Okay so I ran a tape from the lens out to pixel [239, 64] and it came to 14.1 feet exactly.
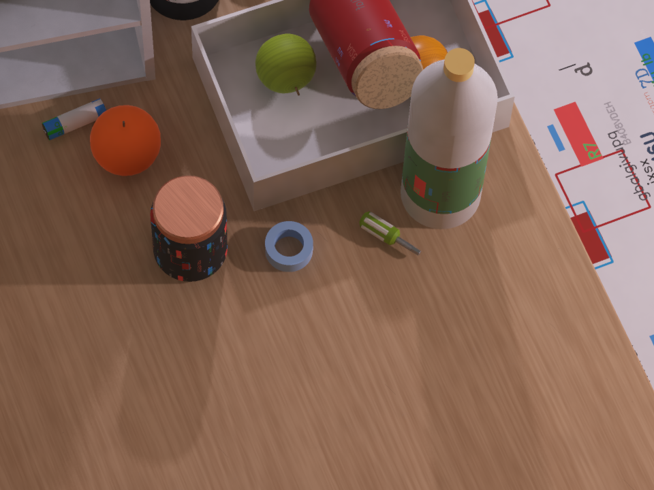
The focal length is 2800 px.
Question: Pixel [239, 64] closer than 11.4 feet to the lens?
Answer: nope

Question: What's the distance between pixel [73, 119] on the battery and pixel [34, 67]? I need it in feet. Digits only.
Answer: 0.4

